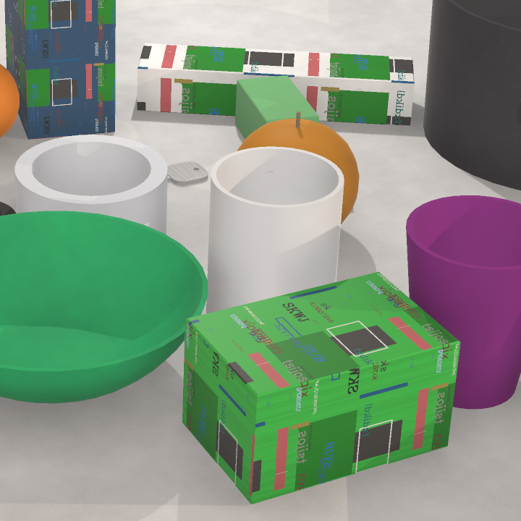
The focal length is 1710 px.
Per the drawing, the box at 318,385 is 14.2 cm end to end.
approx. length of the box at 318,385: 14.2 cm.
